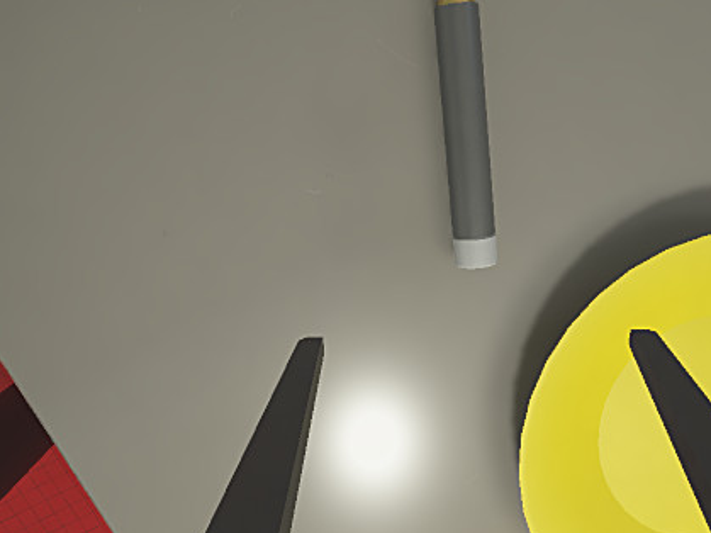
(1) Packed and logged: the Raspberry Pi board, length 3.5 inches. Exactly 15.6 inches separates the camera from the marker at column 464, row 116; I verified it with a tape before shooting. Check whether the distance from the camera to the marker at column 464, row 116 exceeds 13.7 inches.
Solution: yes
